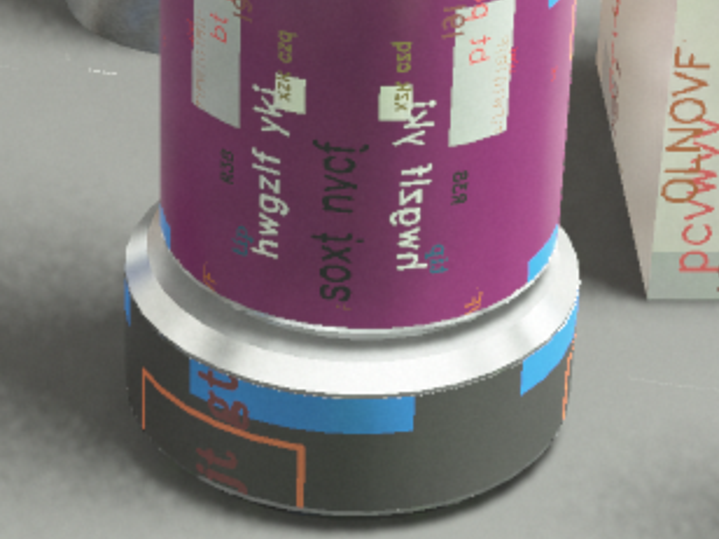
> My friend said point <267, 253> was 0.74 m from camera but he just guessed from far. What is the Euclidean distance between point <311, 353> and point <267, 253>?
Around 0.02 m, point to point.
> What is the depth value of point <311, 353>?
About 0.569 m from the camera.
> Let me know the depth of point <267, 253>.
I'd estimate 0.563 m.
